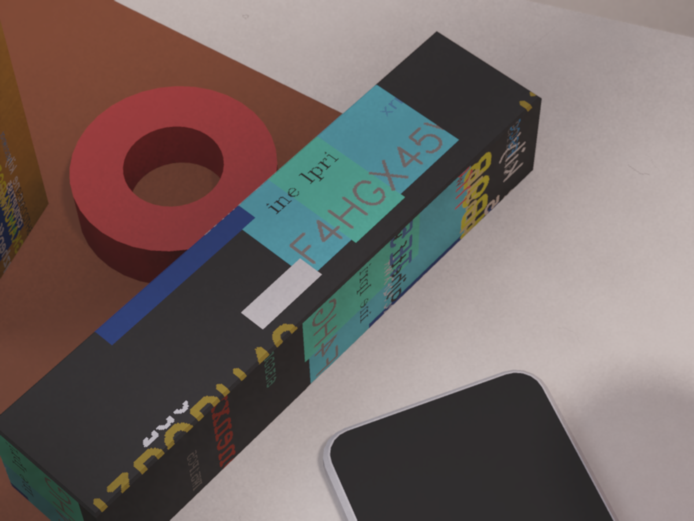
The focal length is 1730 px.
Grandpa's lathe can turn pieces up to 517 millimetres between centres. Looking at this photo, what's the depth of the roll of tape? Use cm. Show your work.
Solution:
Real size ≈ 6.6 cm
Endpoints: (83, 235), (236, 100)
Size in the image = √((236 - 83)² + (235 - 100)²) = 204 px
Depth = focal length × real size / size in the image = 1730 × 6.6 / 204 = 56.0 cm
